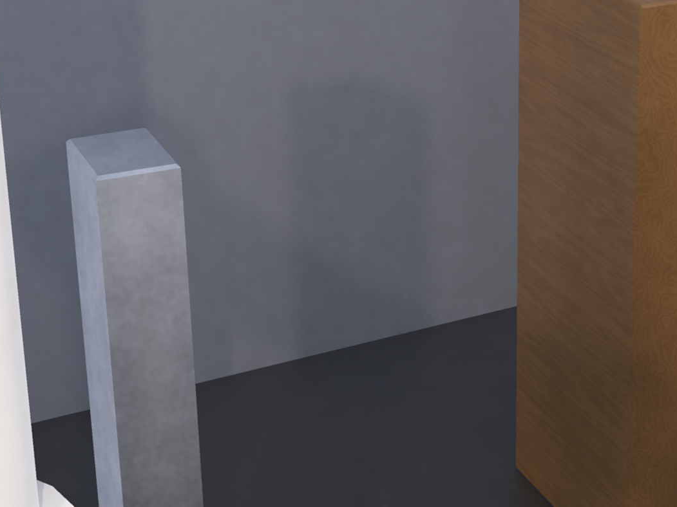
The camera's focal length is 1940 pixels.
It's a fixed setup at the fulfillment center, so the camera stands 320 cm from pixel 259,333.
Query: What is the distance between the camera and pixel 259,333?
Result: 320 cm
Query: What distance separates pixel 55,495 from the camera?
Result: roughly 93.3 cm
